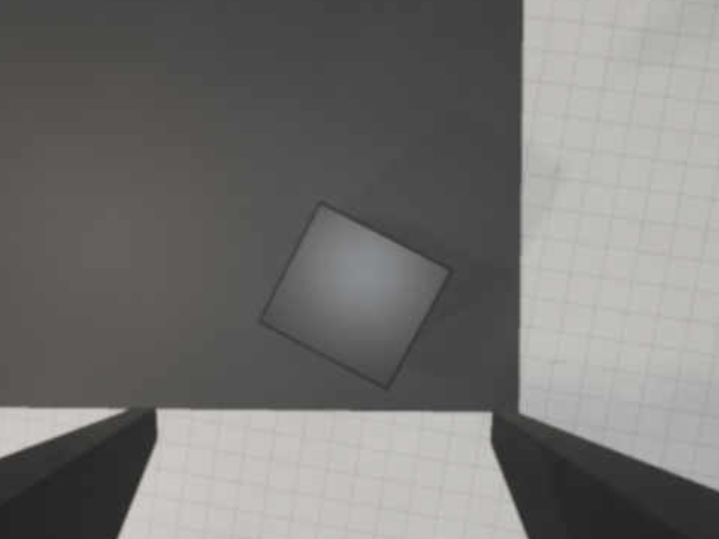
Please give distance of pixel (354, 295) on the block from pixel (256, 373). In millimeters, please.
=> 91 millimetres.
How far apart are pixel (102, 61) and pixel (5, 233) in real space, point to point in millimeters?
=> 94 millimetres.
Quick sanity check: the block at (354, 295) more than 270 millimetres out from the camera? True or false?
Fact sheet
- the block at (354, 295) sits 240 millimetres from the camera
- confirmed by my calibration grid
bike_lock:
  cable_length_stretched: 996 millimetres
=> False.
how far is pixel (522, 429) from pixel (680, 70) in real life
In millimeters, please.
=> 257 millimetres.
